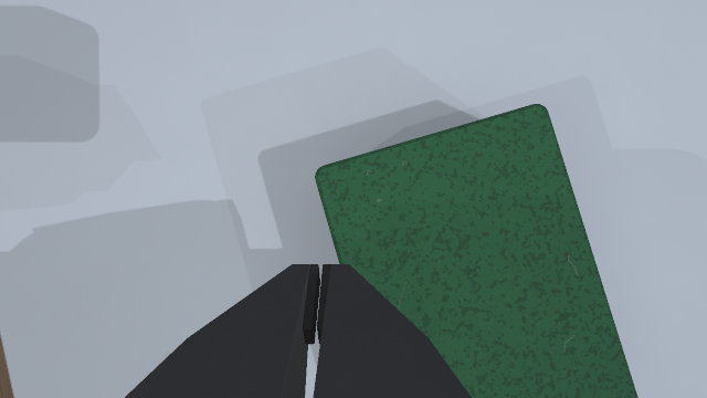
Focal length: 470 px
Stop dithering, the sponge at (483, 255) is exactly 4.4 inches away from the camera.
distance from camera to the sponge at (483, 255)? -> 4.4 inches, as you mentioned.
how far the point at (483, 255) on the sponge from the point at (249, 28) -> 3.9 inches
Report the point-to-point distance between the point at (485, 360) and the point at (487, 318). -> 0.4 inches
